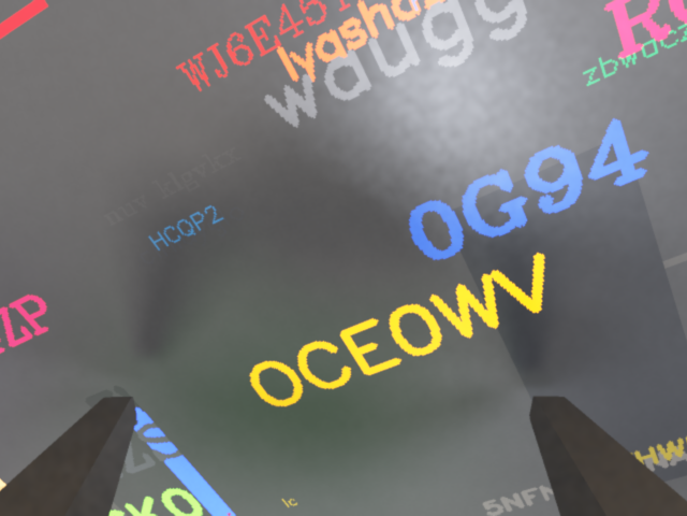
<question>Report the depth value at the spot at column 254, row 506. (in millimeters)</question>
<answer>About 149 millimeters.</answer>
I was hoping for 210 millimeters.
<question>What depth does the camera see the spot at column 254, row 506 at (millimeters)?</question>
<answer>About 149 millimeters.</answer>
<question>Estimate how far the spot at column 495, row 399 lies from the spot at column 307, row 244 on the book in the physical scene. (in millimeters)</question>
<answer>About 54 millimeters.</answer>
